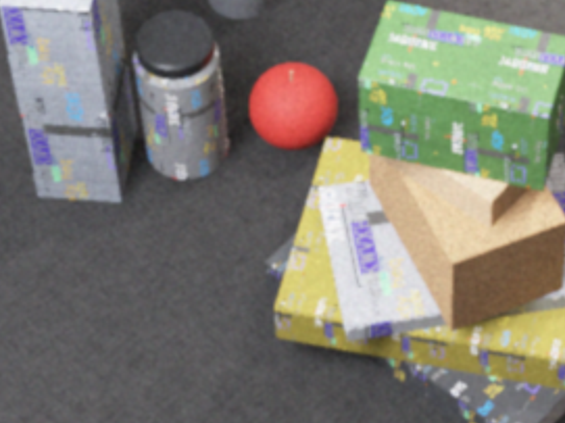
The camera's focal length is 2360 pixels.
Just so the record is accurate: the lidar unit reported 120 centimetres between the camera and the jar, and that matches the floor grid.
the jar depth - 120 centimetres
